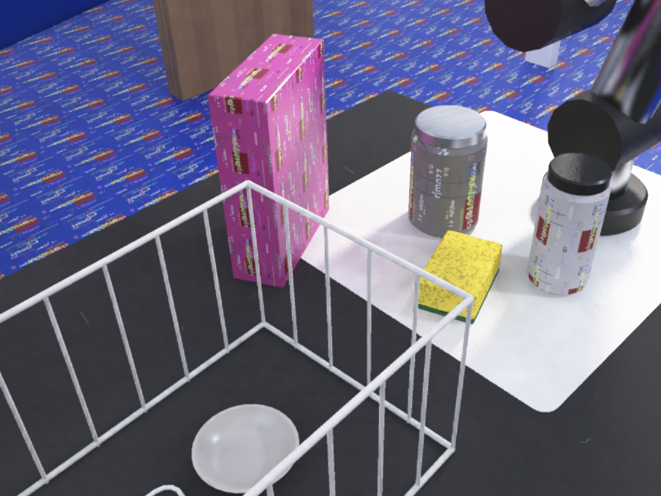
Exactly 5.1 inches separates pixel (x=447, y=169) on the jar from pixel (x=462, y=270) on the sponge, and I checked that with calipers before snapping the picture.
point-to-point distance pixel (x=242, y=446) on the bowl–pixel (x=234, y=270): 9.9 inches.
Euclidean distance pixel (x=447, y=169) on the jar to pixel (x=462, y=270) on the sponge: 5.1 inches.
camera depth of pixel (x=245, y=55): 120.4 inches.
